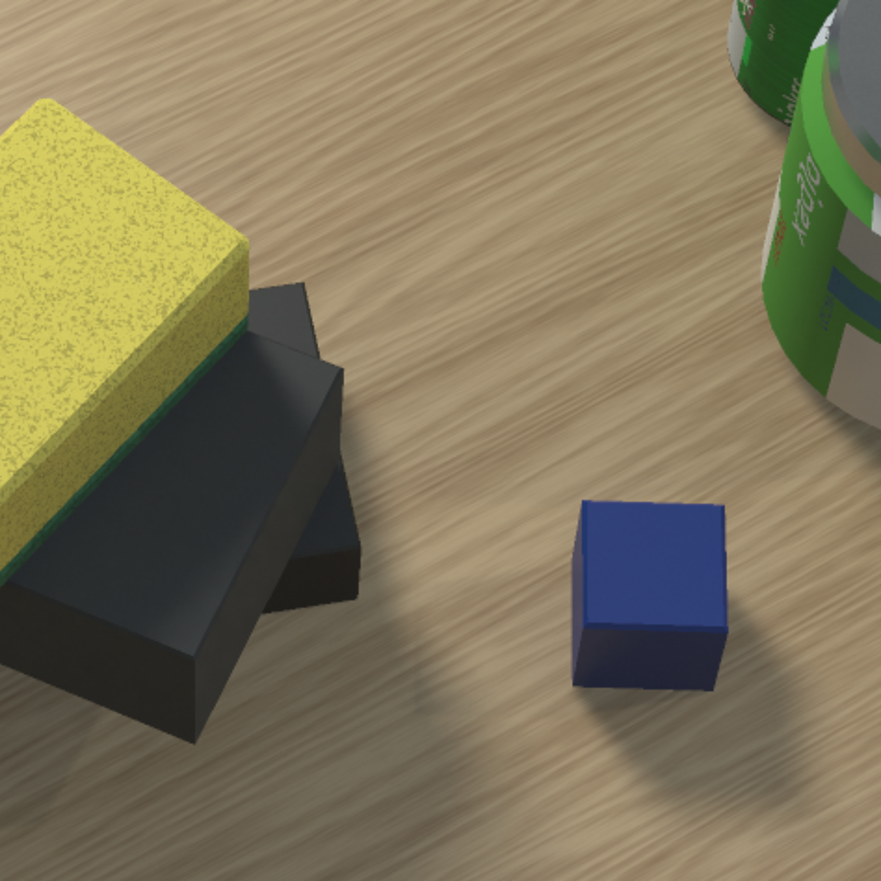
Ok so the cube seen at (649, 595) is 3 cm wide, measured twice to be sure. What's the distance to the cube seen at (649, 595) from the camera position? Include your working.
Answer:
True size = 3.0 cm (as stated)
Opposite edges: (571, 595), (725, 595)
Size in the image = 725 − 571 = 154 px
Focal length ≈ 4150 px
Depth = focal length × true size / size in the image = 4150 × 3.0 / 154 = 80.8 cm
